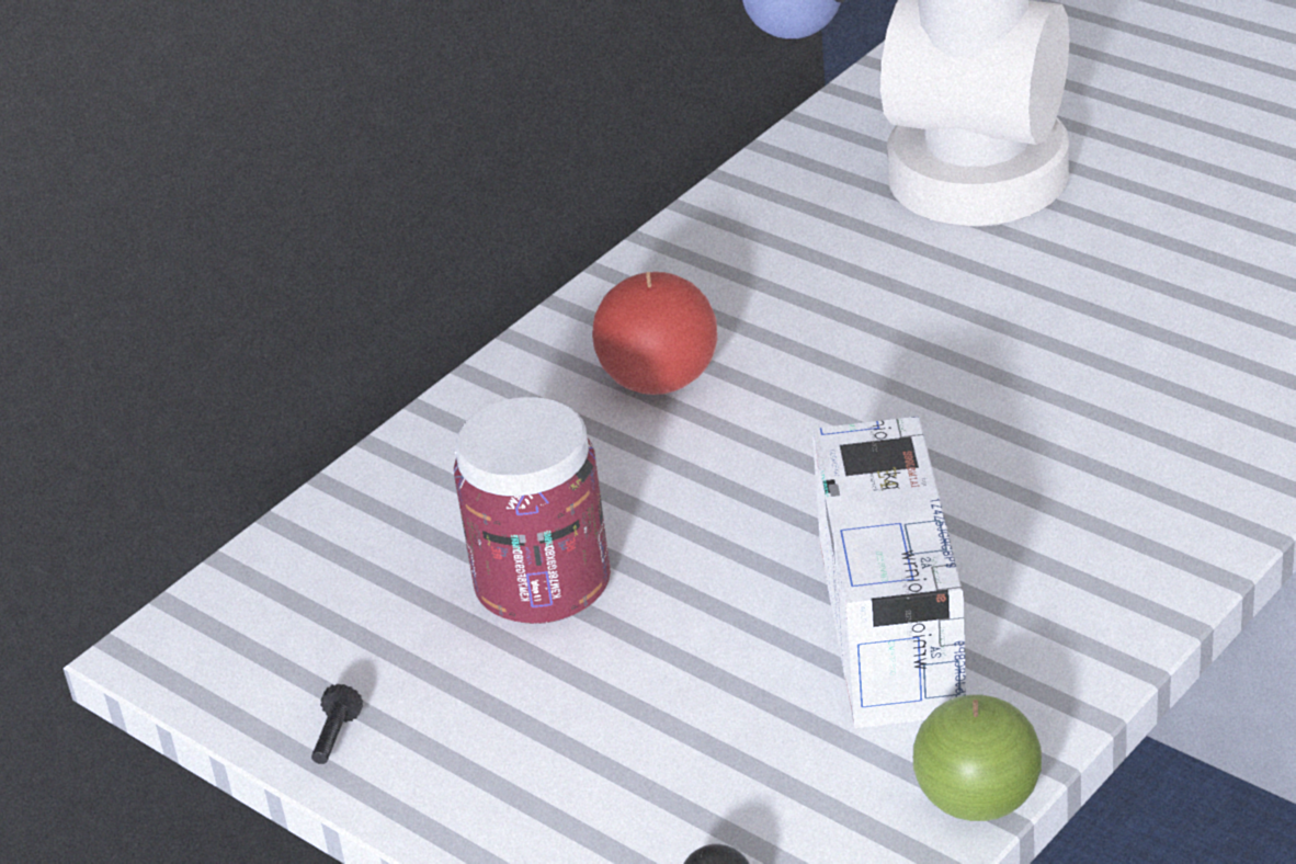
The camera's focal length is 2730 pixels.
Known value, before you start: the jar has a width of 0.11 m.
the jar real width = 0.11 m
